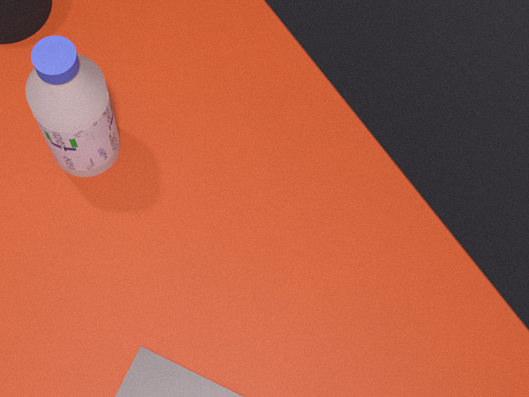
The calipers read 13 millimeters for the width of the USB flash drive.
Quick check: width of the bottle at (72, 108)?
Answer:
56 millimeters
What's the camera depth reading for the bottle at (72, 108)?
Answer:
512 millimeters
